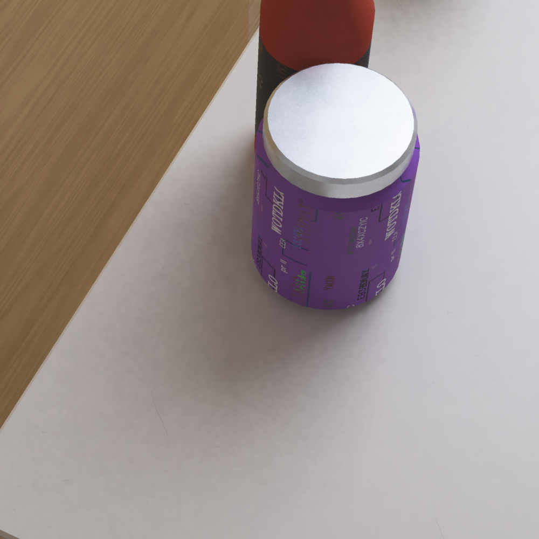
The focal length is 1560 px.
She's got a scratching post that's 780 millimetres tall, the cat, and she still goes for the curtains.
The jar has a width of 78 millimetres.
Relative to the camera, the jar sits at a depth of 728 millimetres.
